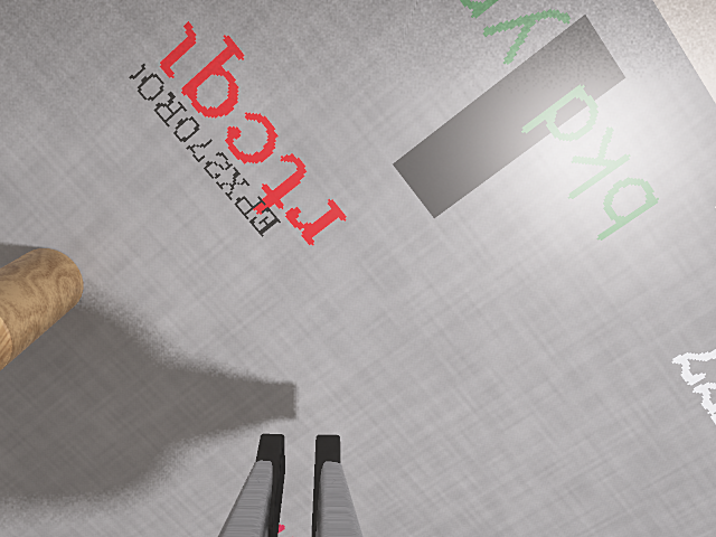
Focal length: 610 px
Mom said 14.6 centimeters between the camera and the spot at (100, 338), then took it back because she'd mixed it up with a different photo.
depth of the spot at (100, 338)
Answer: ~19.6 centimeters.
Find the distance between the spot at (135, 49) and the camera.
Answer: ~16.8 centimeters.
